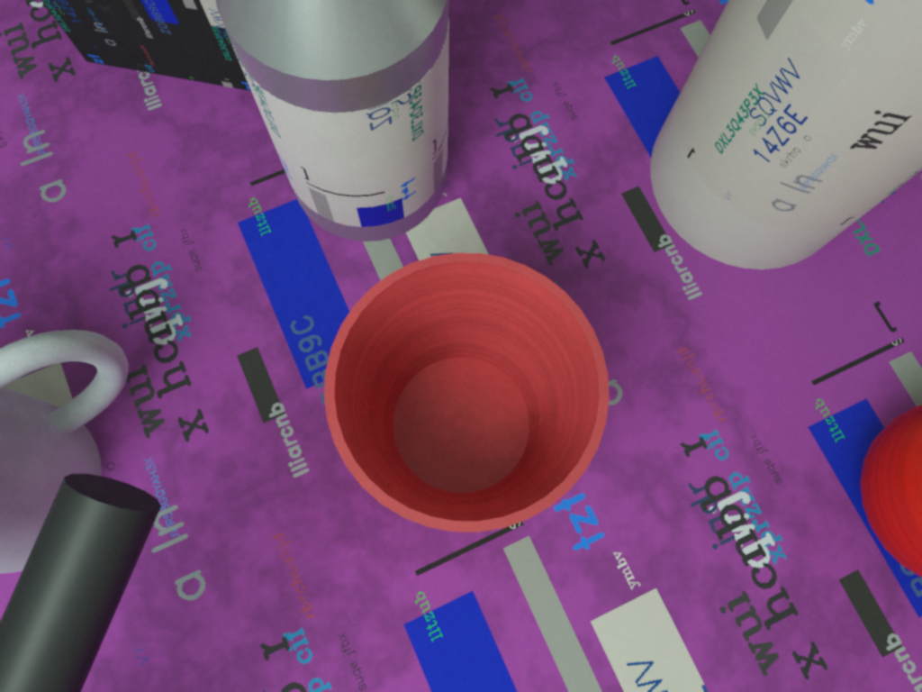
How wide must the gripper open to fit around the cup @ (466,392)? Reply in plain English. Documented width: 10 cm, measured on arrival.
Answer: 10 cm wide.
